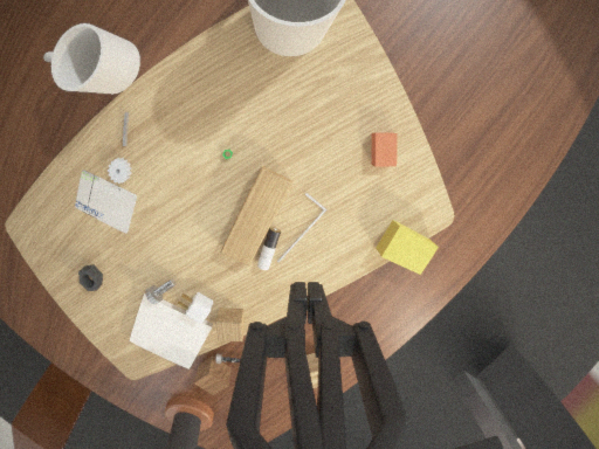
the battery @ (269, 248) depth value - 33.7 centimetres
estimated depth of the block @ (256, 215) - 31.7 centimetres
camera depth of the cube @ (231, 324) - 34.9 centimetres
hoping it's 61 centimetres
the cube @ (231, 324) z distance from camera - 34.9 centimetres
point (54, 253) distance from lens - 33.2 centimetres
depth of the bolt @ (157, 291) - 34.5 centimetres
